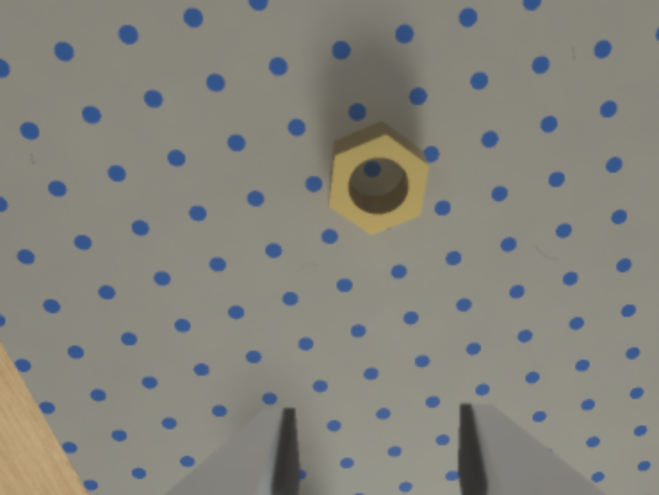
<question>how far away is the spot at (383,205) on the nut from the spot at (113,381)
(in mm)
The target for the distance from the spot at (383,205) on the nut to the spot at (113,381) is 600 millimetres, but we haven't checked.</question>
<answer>135 millimetres.</answer>
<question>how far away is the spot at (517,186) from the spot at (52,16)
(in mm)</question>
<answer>169 millimetres.</answer>
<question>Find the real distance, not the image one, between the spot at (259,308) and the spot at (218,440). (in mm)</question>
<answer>68 millimetres.</answer>
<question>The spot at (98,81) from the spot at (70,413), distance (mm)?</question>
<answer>141 millimetres.</answer>
